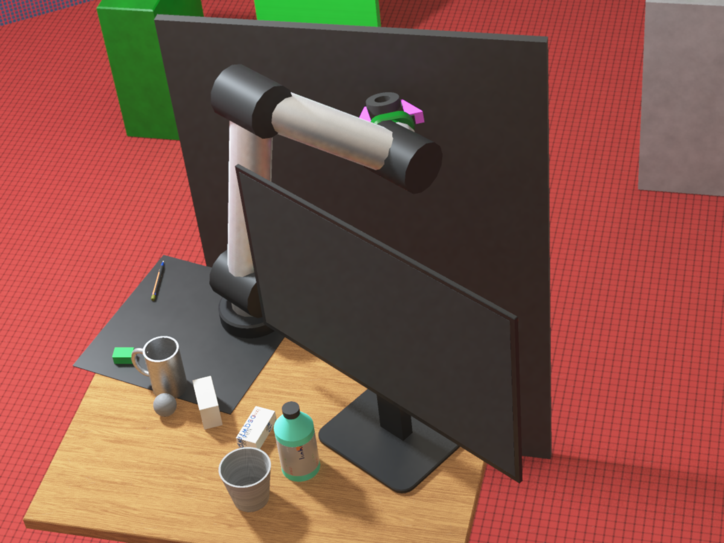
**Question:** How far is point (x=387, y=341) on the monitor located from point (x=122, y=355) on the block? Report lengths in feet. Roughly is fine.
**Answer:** 2ft

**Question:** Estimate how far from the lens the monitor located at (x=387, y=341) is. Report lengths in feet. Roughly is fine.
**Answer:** 8ft

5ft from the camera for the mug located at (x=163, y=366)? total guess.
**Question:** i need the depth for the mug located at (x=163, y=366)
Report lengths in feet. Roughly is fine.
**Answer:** 9ft

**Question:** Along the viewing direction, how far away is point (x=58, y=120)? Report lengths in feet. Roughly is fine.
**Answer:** 16ft

